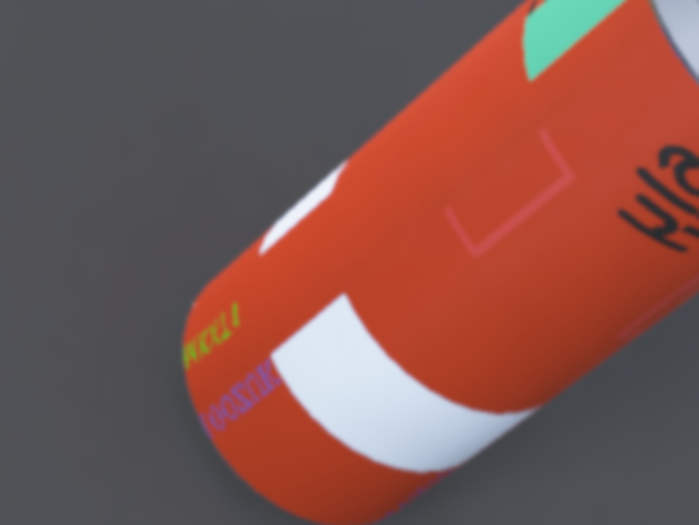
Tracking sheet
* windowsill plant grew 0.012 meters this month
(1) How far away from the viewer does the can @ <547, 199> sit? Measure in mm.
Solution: 402 mm
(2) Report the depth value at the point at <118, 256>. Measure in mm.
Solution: 478 mm
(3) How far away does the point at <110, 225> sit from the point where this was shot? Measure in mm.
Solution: 481 mm
